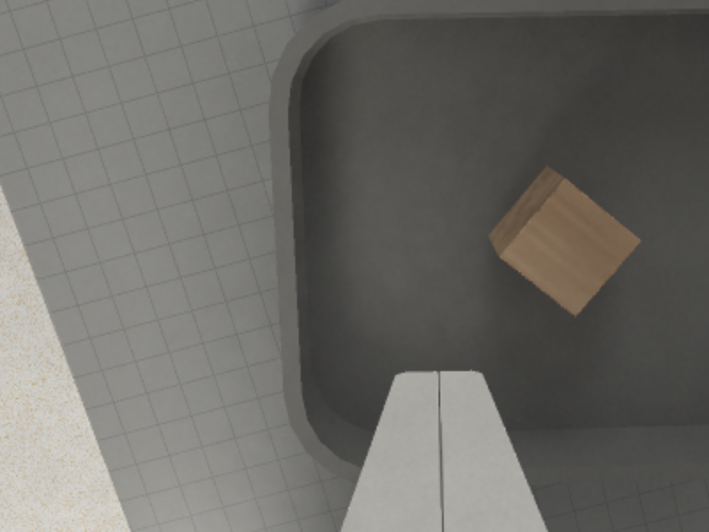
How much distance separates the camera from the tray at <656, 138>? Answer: 23.9 centimeters.
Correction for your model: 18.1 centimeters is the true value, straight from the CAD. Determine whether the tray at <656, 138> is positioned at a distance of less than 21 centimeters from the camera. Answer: Yes.
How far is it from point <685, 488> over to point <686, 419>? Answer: 2.1 centimeters.
